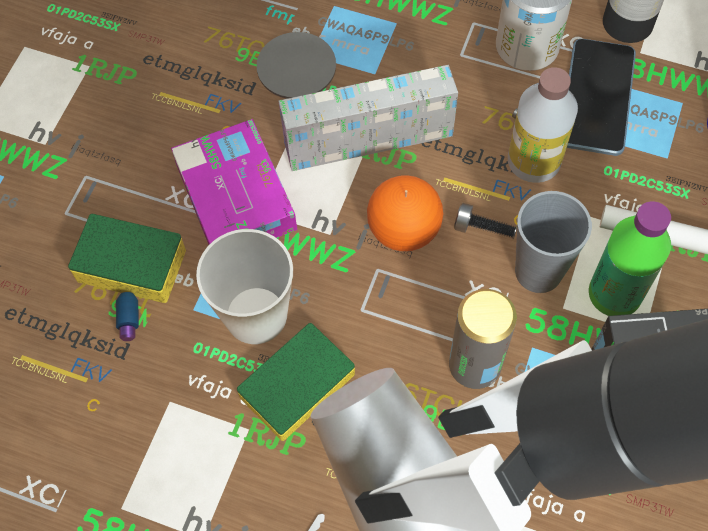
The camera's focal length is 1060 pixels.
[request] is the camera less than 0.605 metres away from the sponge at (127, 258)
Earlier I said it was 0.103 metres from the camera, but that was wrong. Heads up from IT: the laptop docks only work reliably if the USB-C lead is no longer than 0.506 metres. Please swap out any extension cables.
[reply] no
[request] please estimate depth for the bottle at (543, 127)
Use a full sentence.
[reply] Relative to the camera, the bottle at (543, 127) sits at a depth of 1.065 metres.
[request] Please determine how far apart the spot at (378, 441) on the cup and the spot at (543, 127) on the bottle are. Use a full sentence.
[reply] The straight-line distance between the spot at (378, 441) on the cup and the spot at (543, 127) on the bottle is 0.526 metres.
